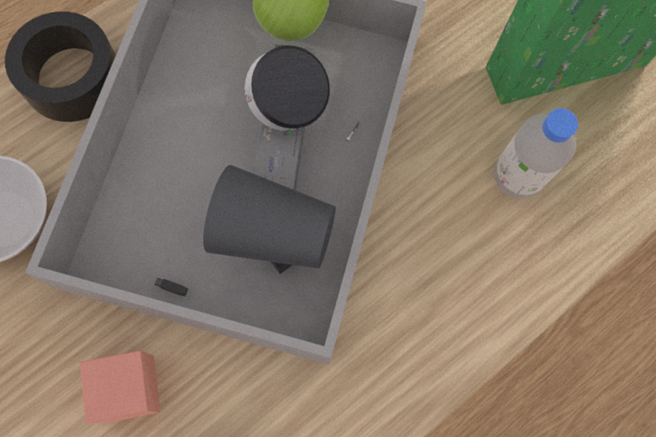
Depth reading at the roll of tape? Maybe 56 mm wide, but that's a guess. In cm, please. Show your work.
Actual size ≈ 11.5 cm
Opposite edges: (8, 43), (104, 82)
Size in the image = √((104 - 8)² + (82 - 43)²) = 104 px
Focal length ≈ 680 px
Depth = focal length · actual size / size in the image = 680 · 11.5 / 104 = 75.2 cm
